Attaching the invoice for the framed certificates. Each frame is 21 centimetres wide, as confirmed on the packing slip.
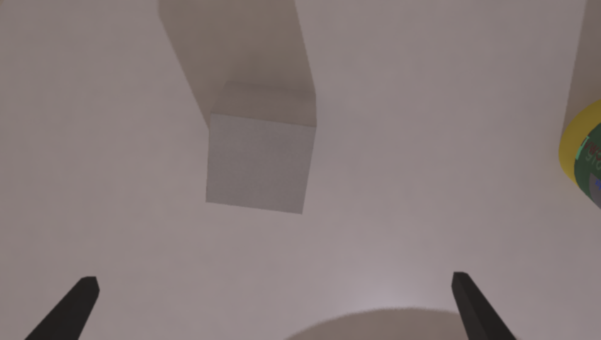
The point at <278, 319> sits 27.5 centimetres from the camera.
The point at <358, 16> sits 19.5 centimetres from the camera.
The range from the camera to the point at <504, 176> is 22.9 centimetres.
